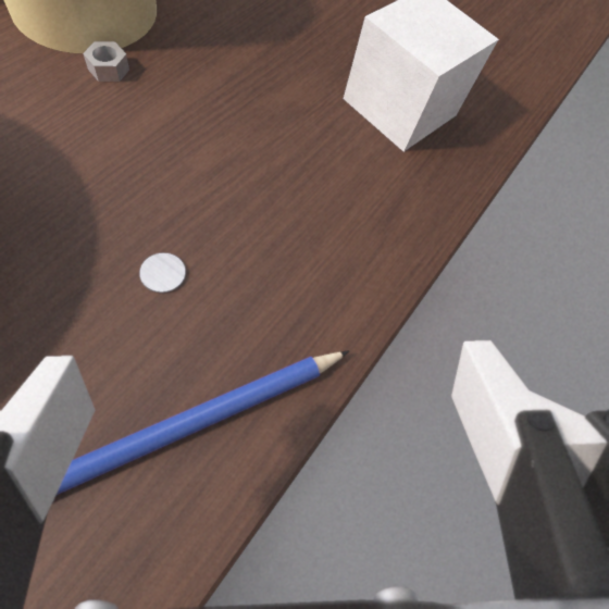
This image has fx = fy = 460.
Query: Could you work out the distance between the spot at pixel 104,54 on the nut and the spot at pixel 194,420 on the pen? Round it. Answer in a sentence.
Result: It's about 21 centimetres.
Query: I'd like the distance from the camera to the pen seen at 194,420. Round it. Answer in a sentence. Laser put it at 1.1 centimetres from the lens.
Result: That 1.1 centimetres doesn't fit this picture. I'd estimate 18 centimetres.
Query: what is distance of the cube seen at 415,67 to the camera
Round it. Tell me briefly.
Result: Maybe 23 centimetres.
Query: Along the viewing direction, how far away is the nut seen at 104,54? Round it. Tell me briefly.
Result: Around 26 centimetres.
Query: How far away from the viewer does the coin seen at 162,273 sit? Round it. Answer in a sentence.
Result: The coin seen at 162,273 sits about 21 centimetres away.
